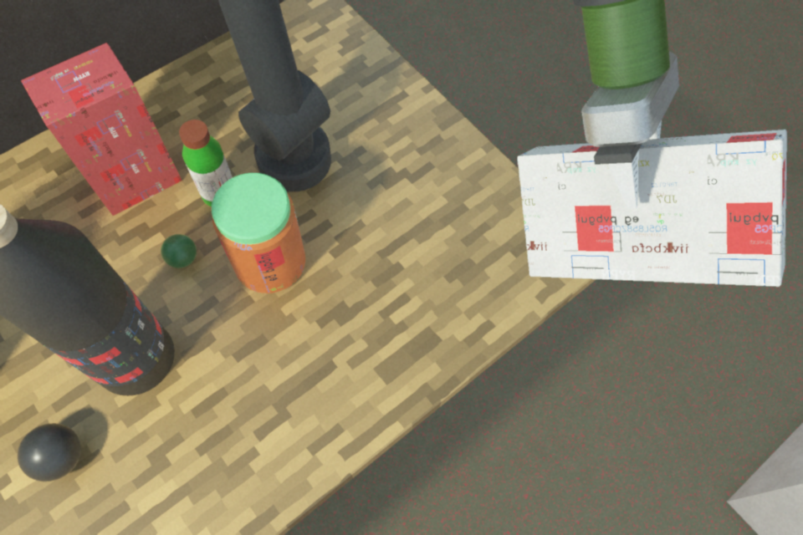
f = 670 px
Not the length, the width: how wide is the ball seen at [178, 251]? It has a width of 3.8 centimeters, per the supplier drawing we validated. 3.8 centimeters
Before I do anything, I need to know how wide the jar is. ~8 centimeters
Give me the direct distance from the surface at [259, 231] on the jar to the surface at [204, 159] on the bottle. ~14 centimeters
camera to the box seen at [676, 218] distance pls ~43.2 centimeters
